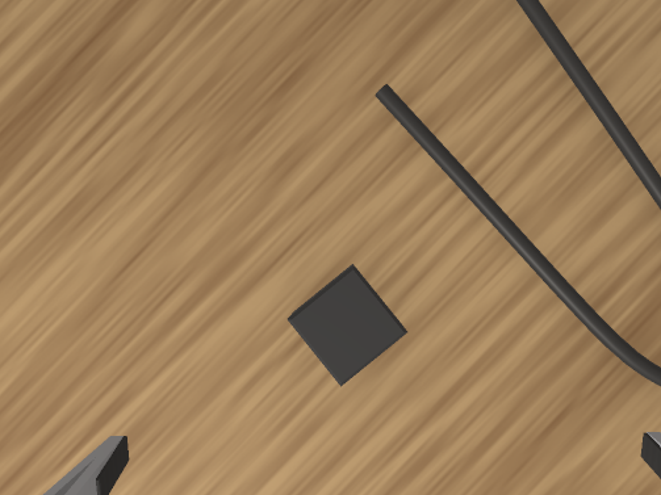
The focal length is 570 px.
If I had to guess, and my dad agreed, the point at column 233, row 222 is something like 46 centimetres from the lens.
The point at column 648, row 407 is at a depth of 23 centimetres.
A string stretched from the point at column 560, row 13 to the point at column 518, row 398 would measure 16 centimetres.
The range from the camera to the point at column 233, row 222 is 23 centimetres.
